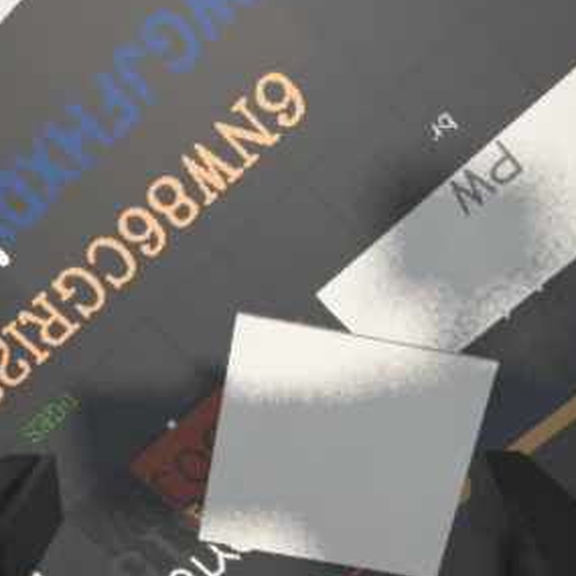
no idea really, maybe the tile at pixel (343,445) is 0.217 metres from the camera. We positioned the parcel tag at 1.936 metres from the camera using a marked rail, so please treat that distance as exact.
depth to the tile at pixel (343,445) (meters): 0.208
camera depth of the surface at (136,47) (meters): 0.181
